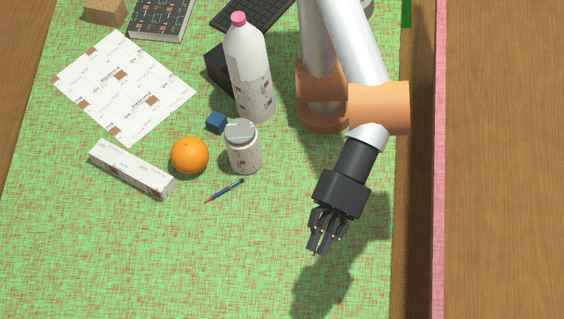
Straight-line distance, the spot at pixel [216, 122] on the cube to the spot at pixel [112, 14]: 0.4 metres.
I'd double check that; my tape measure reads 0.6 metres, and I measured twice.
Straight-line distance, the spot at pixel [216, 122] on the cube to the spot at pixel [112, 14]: 0.6 metres.
